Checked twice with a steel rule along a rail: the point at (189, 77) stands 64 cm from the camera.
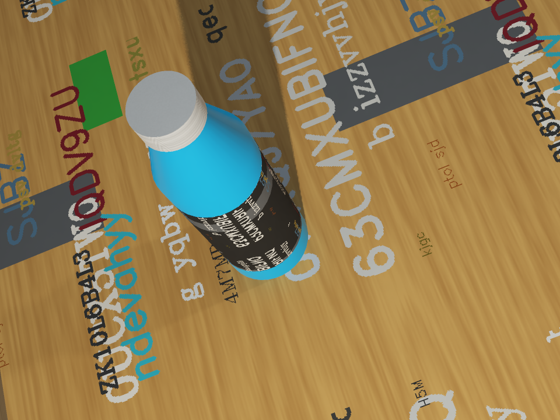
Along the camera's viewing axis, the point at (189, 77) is 64 cm out.
